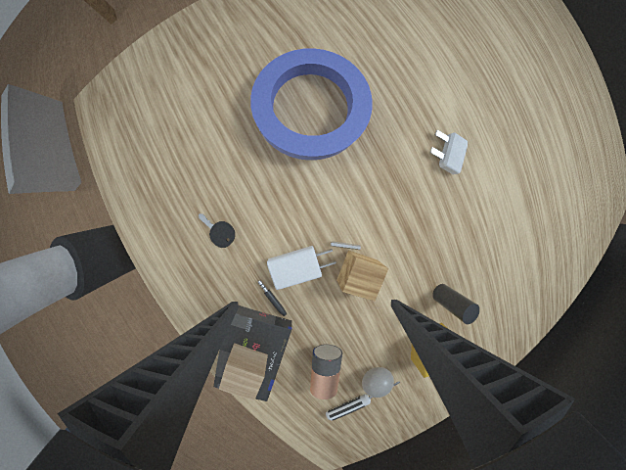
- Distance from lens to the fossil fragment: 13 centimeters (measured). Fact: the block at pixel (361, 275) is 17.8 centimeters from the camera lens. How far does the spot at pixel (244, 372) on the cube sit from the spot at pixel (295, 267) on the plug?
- Approximately 9.1 centimeters
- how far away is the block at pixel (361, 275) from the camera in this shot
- 17.8 centimeters
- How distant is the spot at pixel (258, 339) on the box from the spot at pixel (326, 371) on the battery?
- Approximately 6.4 centimeters
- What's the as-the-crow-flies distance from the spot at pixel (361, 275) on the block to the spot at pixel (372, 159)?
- Approximately 9.4 centimeters
